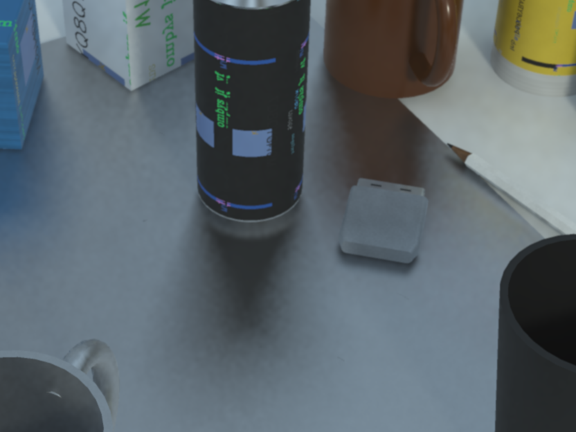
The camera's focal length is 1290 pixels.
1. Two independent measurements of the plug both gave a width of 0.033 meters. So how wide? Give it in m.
0.033 meters
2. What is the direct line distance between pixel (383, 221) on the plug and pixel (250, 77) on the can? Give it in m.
I get 0.091 meters.
